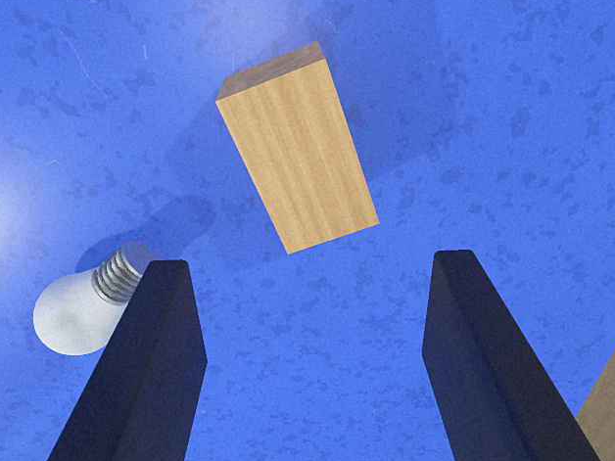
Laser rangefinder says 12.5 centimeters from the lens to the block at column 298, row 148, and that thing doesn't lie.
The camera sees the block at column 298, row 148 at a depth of 12.5 centimeters.
